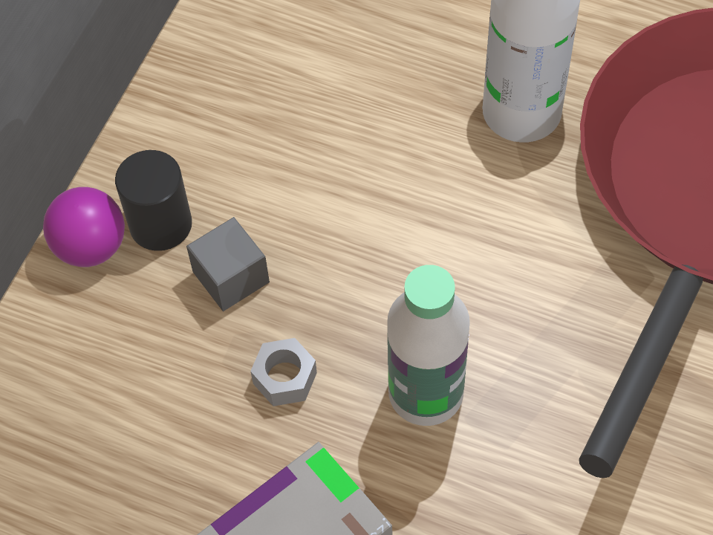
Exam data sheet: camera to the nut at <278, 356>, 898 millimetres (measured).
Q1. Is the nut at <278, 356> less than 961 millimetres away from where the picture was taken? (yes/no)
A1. yes

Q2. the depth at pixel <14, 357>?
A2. about 913 millimetres

